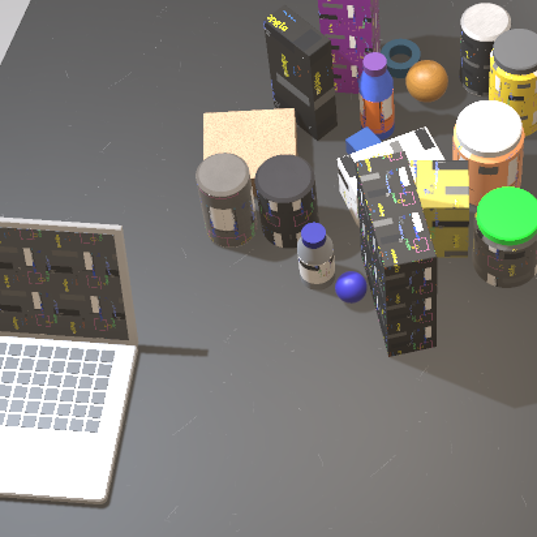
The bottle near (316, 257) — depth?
206 cm

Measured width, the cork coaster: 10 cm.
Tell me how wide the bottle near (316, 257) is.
4 cm

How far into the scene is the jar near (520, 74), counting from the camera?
214 cm

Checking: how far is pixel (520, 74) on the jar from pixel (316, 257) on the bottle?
35 cm

